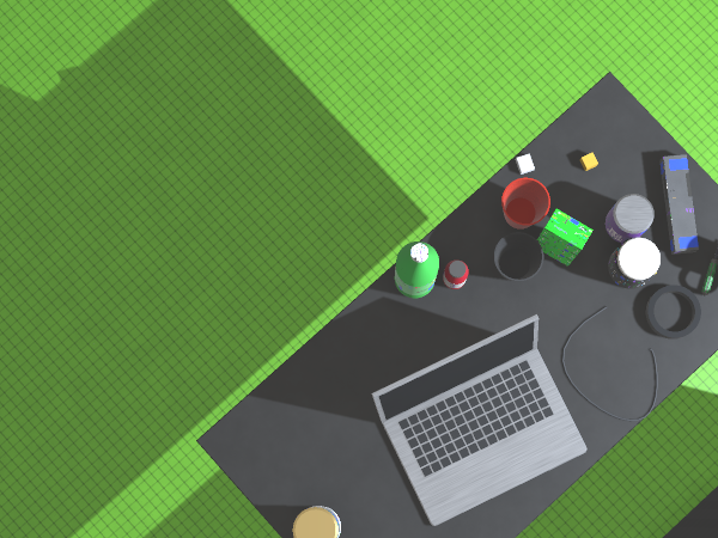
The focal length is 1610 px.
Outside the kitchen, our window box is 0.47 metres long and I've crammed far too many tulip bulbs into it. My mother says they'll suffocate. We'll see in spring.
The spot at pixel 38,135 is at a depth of 3.95 metres.
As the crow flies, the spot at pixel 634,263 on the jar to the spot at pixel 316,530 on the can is 0.77 metres.
